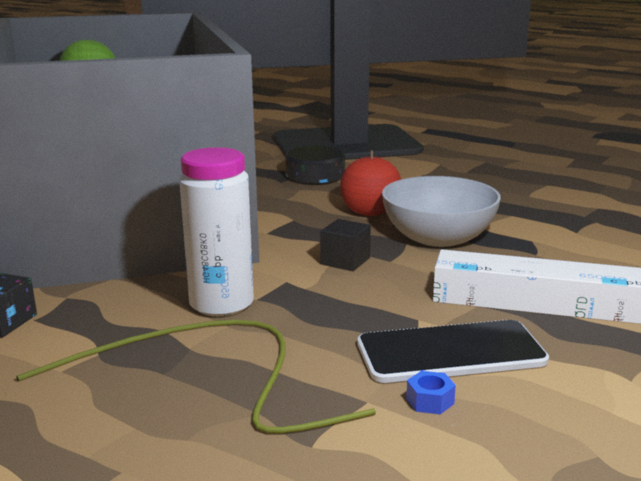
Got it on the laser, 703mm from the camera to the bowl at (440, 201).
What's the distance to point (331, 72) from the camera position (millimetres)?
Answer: 903
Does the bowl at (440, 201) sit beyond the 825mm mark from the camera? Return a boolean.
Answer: false
